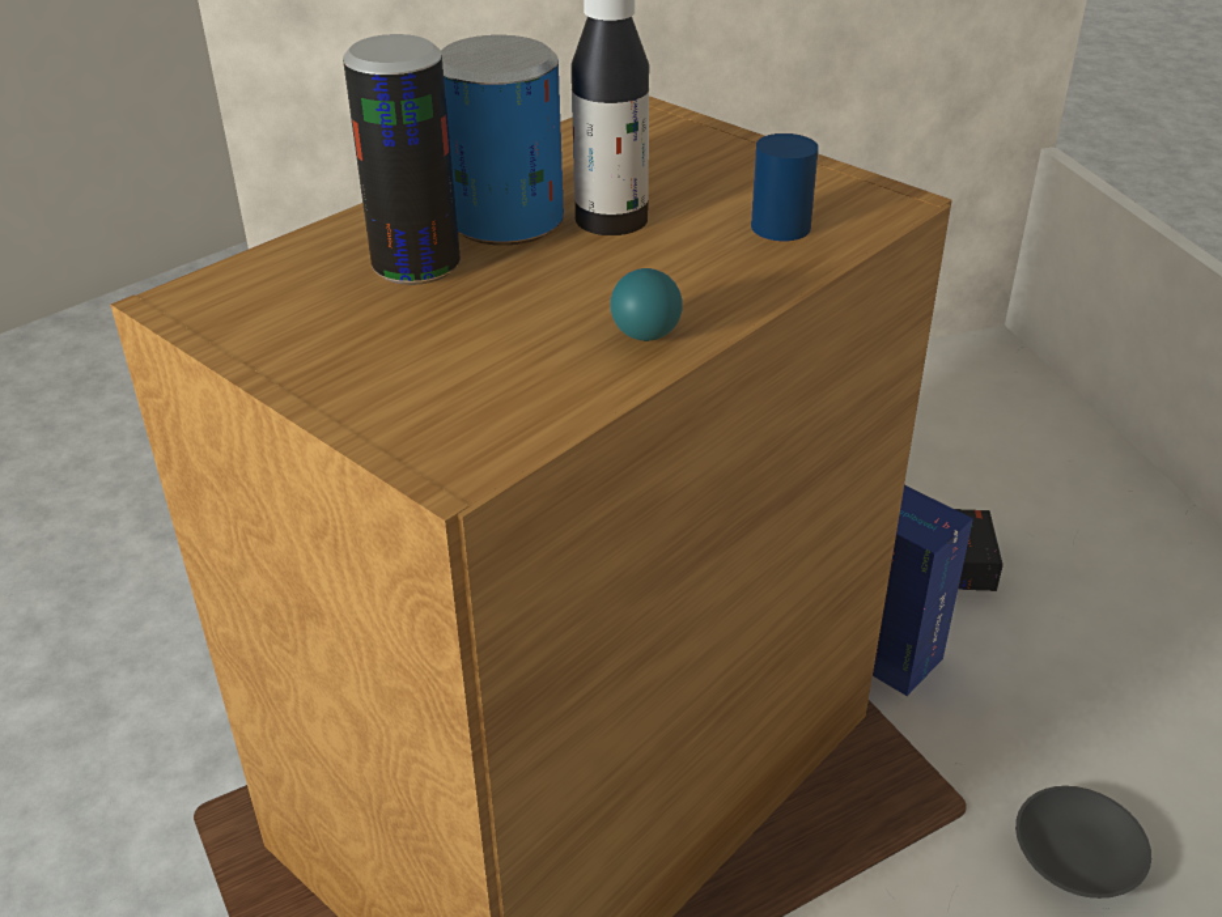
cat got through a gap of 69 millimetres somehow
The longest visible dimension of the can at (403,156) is 139 millimetres.
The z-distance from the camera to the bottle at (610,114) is 751 millimetres.
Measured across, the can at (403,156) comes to 52 millimetres.
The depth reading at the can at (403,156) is 693 millimetres.
